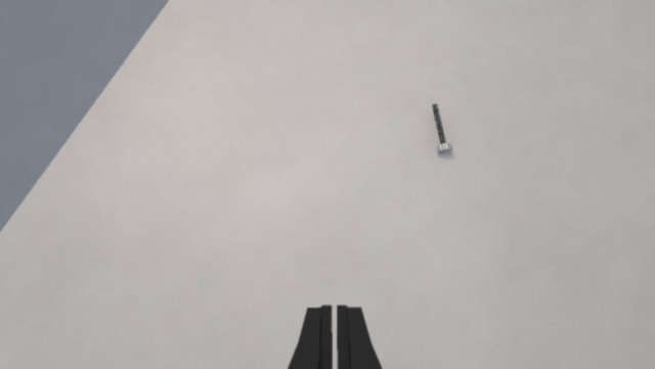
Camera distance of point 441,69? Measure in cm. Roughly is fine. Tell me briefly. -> Its depth is about 20 centimeters.
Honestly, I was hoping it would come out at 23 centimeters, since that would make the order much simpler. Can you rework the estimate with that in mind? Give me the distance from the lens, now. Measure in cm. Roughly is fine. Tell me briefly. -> 20 centimeters or so.
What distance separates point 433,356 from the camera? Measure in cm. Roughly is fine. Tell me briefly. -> Estimated at 17 centimeters.
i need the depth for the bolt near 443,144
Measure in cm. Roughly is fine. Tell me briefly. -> About 19 centimeters from the camera.
